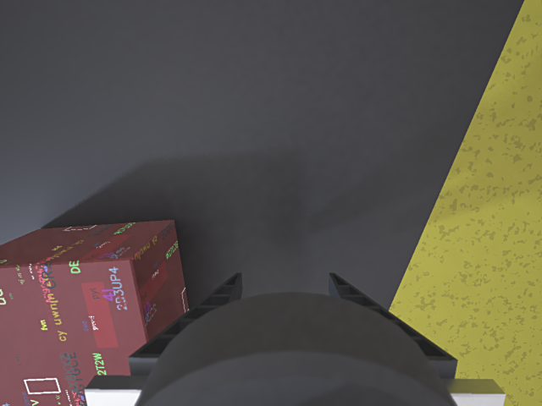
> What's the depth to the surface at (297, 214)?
17.5 cm
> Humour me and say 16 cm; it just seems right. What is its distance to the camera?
17.5 cm
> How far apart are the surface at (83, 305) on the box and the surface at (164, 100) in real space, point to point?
10.7 cm
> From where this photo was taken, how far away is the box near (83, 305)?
13.1 cm
